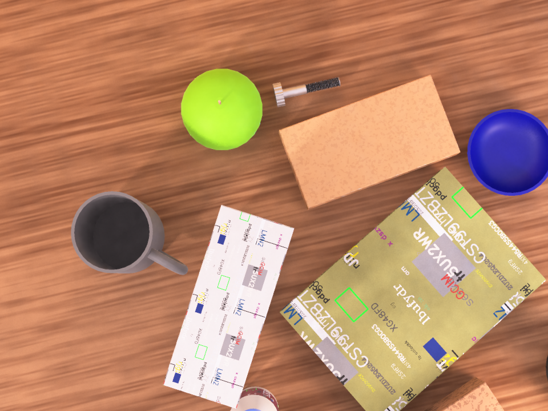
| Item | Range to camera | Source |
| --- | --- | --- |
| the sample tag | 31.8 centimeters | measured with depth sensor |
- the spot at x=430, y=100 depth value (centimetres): 102.4
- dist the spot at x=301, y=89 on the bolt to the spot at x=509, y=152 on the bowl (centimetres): 21.7
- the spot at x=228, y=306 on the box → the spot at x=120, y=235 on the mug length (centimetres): 23.6
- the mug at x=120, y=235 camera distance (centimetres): 103.8
